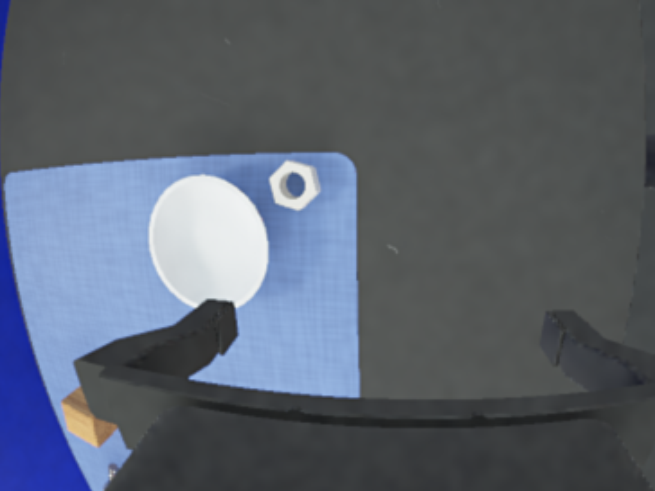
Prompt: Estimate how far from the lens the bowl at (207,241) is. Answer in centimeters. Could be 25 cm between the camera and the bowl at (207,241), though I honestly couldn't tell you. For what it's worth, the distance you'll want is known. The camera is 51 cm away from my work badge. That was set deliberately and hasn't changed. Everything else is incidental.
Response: 26.6 cm.

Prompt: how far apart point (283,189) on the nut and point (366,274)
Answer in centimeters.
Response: It comes to 7.4 cm.

